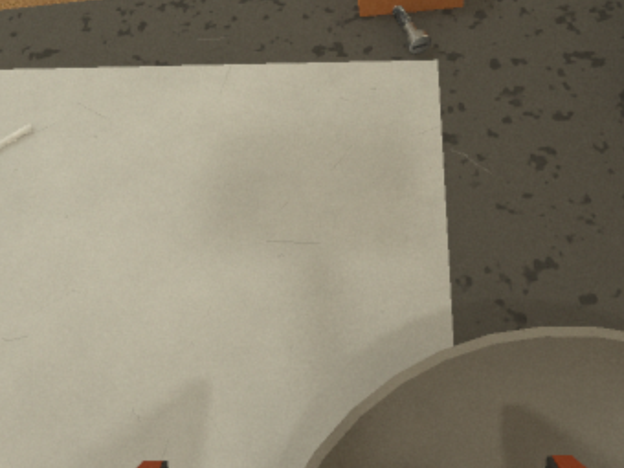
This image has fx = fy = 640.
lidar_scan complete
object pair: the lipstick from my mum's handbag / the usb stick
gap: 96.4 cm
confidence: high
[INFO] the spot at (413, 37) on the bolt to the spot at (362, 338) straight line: 14.7 cm
